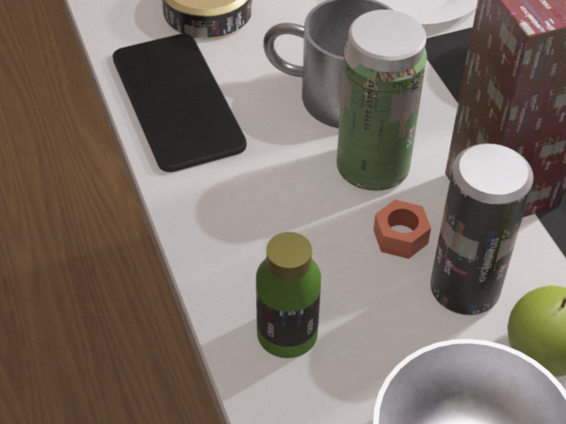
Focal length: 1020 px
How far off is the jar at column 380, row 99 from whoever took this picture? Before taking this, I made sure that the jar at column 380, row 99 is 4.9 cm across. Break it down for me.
Physical size: about 4.9 cm (your figure)
Edges: (341, 97), (419, 103)
Size in the image = sqrt((419 - 341)^2 + (103 - 97)^2) = 78 px
Depth = focal length * physical size / size in the image = 1020 * 4.9 / 78 = 64.1 cm
